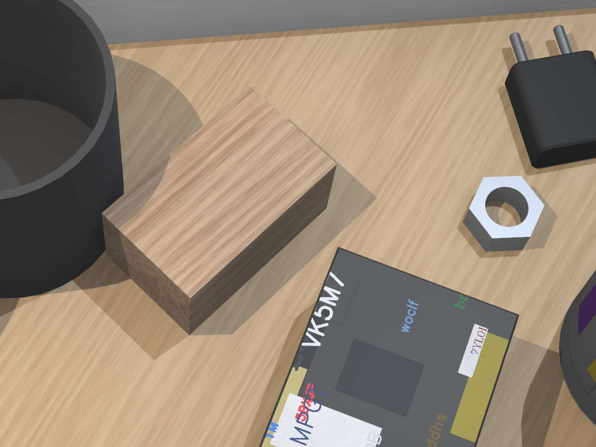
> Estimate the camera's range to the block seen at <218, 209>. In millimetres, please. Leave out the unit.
514
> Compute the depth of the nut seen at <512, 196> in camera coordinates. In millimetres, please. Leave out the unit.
561
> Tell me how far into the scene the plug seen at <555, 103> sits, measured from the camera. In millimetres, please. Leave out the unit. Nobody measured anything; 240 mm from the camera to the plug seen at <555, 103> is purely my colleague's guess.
566
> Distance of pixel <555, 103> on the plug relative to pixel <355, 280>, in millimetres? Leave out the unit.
125
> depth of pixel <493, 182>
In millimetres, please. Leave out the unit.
556
